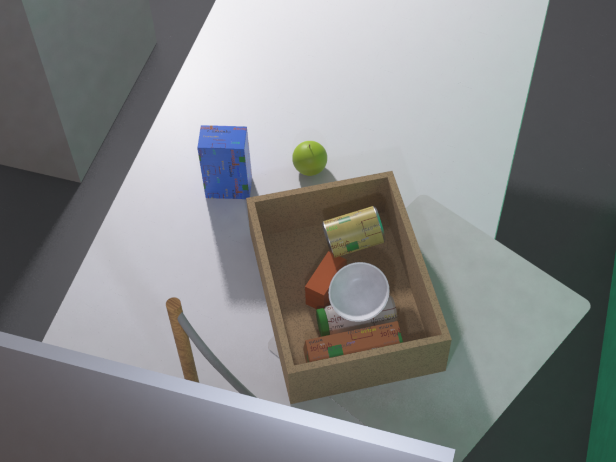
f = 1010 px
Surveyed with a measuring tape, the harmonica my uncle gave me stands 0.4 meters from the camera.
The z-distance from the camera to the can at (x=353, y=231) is 1.9 meters.
